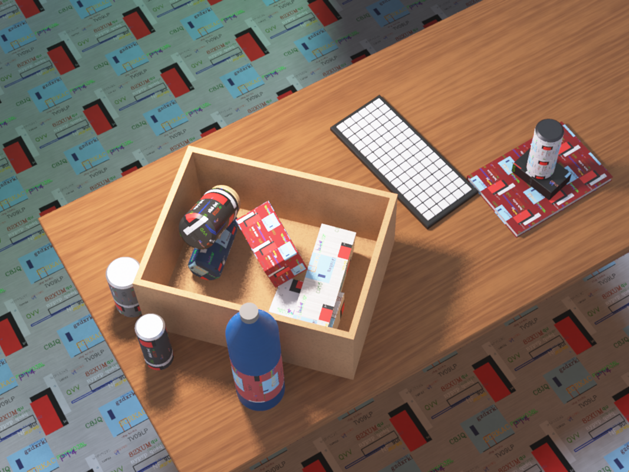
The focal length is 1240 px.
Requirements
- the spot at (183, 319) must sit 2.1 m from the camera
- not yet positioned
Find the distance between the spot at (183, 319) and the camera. It's roughly 2.23 m from the lens.
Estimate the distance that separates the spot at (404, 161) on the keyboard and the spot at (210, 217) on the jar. Roughly 0.46 m.
